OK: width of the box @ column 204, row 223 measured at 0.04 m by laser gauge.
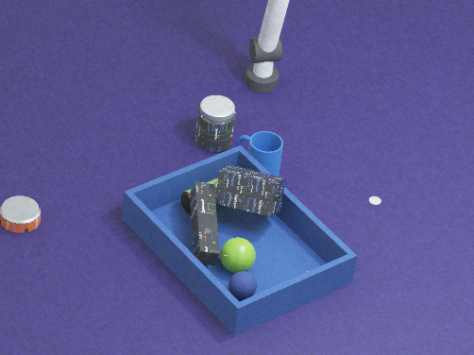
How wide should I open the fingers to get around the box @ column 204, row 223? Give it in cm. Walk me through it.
Actual span = 4.0 cm (as stated)
Answer: 4.0 cm
